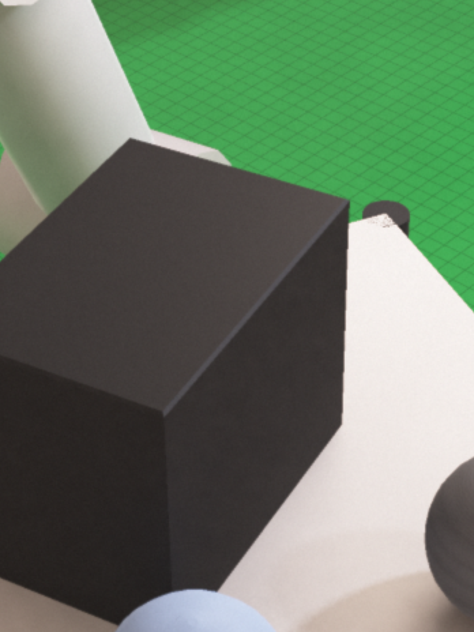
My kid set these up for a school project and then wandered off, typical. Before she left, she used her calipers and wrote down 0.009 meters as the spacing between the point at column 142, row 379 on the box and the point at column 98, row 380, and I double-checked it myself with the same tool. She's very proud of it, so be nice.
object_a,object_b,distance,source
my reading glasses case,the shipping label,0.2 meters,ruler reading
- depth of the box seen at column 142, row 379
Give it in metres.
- approximately 0.389 meters
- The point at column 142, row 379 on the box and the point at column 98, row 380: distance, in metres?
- 0.009 meters
